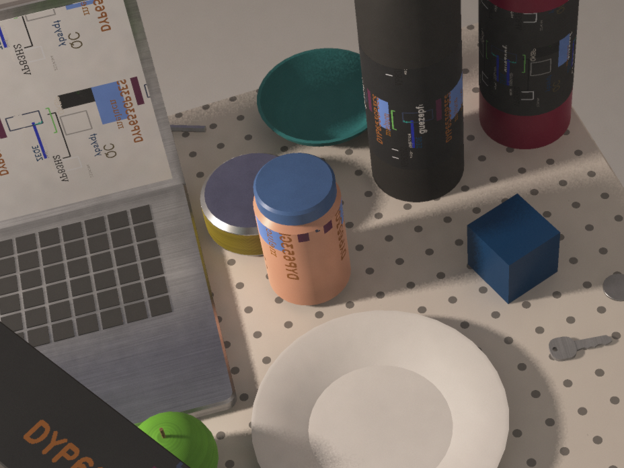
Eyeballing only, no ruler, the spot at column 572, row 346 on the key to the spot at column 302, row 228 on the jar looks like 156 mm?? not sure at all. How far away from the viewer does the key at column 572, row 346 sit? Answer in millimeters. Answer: 977 mm
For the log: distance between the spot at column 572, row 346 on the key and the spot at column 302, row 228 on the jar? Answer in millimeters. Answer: 216 mm
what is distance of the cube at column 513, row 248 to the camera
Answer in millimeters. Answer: 981 mm
